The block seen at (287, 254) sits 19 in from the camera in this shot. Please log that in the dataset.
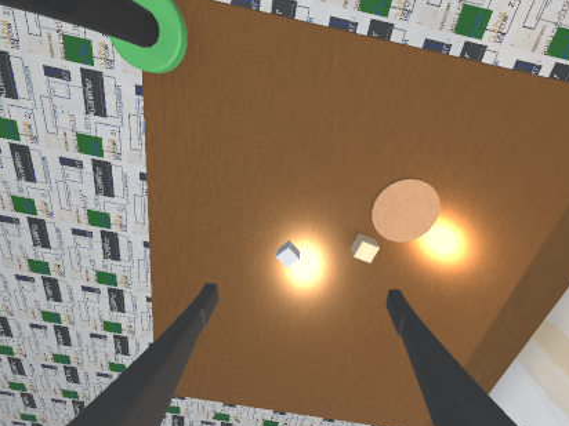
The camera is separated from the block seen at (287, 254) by 19 in.
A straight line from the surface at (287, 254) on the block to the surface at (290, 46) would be 12.7 in long.
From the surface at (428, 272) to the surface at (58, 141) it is 66 in.
